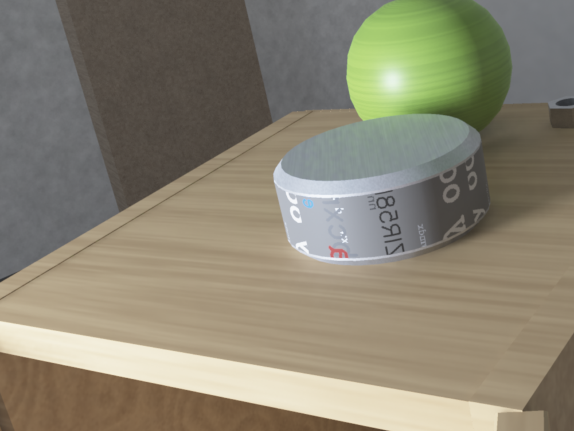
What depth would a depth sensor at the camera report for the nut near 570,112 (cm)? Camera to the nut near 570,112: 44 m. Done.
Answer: About 44.4 centimeters, going by the photo. Is 44 m a typo?
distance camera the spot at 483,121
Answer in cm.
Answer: 44.1 centimeters
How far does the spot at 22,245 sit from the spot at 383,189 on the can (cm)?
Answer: 395.2 centimeters
